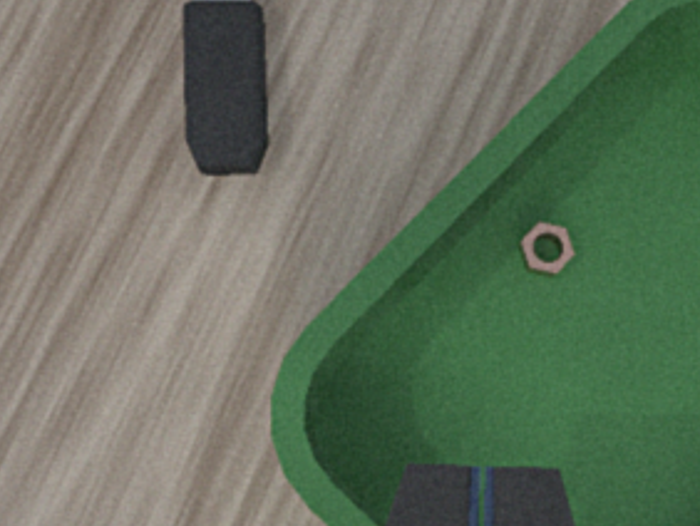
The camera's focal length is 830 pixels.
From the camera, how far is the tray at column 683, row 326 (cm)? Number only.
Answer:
16.7
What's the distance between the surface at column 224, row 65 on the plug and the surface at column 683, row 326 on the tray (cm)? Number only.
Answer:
10.9
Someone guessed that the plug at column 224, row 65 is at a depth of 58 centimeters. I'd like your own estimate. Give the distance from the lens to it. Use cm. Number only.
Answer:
17.9
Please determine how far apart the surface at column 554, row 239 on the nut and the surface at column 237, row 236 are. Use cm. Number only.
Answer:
6.6
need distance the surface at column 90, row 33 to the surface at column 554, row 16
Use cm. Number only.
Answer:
10
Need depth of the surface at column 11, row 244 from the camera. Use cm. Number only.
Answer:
18
